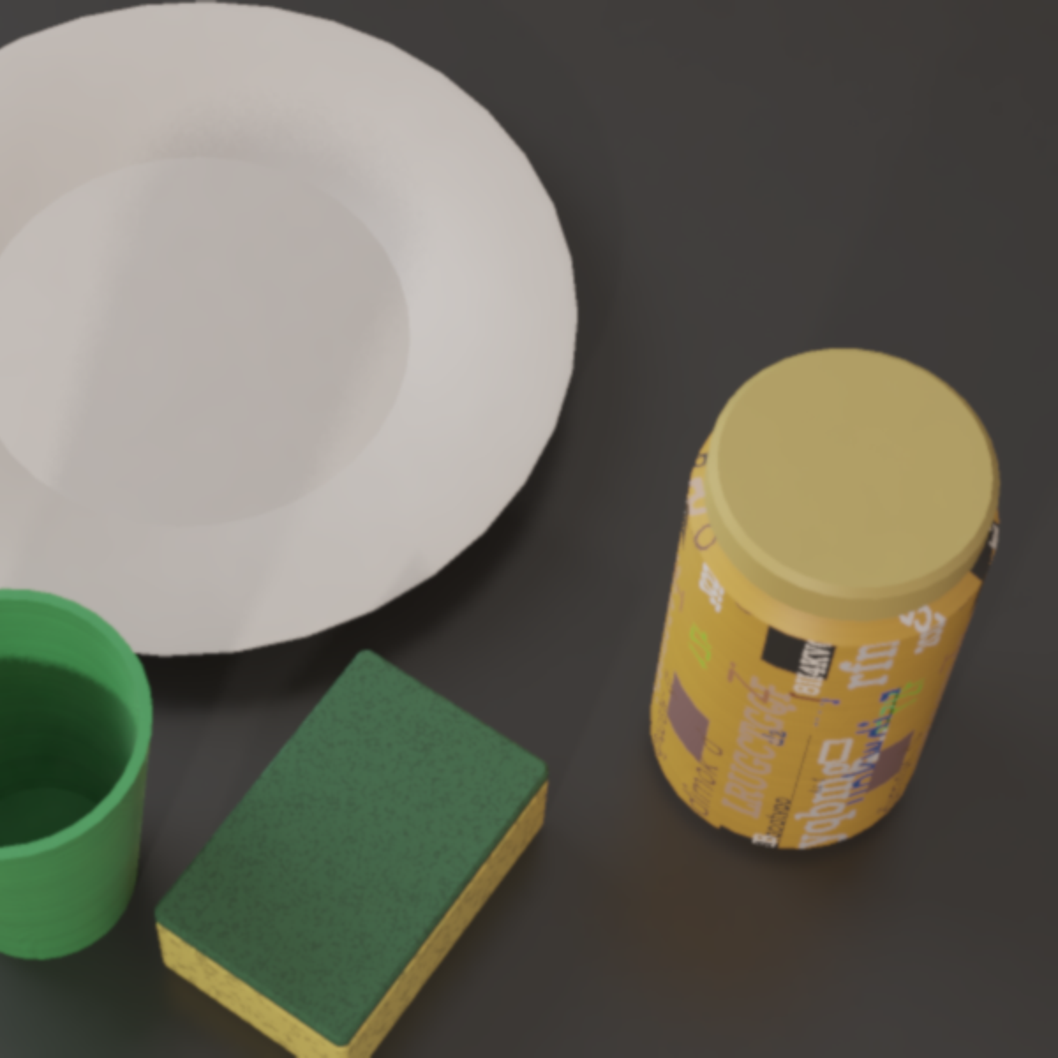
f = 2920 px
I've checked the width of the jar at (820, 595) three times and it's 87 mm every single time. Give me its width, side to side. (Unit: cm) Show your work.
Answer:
True size = 8.7 cm (your figure)
So the width is 8.7 cm.
